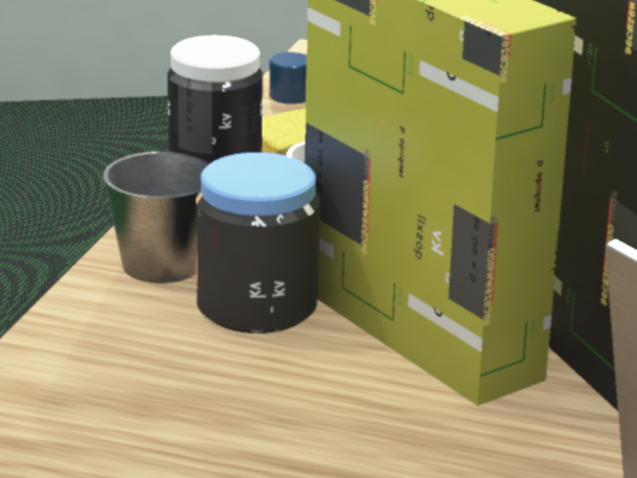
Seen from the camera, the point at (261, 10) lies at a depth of 4.16 m.
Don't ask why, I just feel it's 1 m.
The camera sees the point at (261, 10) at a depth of 4.16 m.
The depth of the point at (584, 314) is 1.3 m.
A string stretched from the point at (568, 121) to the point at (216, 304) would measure 0.29 m.
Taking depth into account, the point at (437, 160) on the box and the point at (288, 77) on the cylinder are 0.53 m apart.
